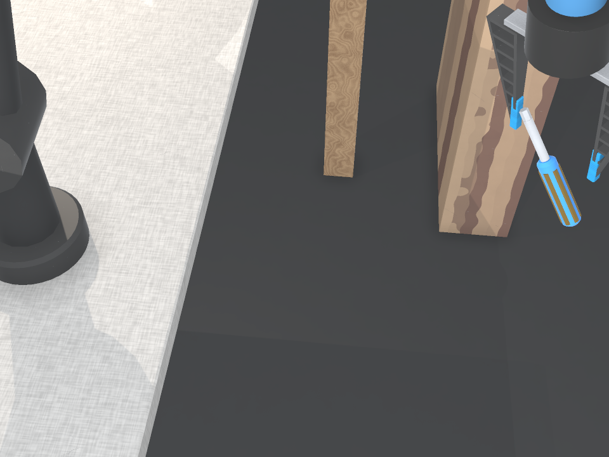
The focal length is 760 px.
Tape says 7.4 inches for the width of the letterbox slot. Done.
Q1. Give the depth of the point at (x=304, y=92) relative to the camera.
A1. 88.2 inches

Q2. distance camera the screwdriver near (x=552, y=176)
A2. 27.1 inches

